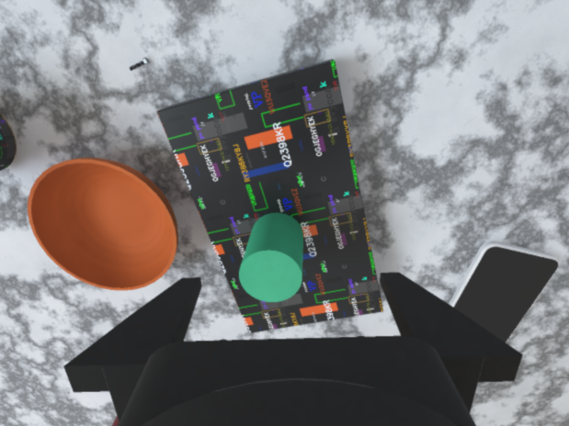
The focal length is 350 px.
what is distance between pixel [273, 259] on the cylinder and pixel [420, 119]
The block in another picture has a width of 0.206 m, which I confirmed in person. 0.161 m
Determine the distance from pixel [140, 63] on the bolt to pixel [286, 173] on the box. 0.14 m
